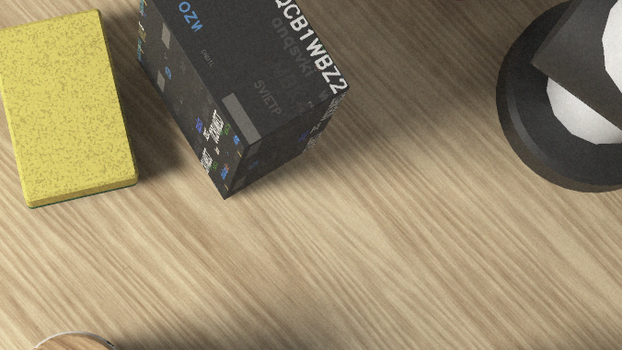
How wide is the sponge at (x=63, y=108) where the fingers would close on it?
67 millimetres, roughly.
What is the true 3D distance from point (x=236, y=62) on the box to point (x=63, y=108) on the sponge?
165 millimetres or so.
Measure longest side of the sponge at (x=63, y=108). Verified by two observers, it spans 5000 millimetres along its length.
I think there's been a mix-up: it looks like 108 millimetres, not 5000 millimetres.
